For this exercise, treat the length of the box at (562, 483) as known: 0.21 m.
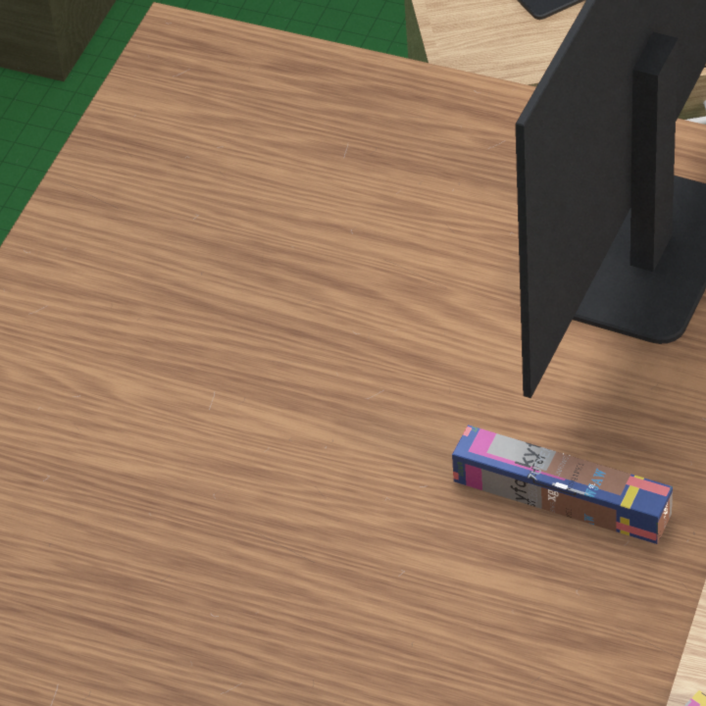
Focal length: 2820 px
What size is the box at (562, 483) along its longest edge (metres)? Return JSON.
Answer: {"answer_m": 0.21}
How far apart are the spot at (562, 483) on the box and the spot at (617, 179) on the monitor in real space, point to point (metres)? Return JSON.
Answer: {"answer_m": 0.3}
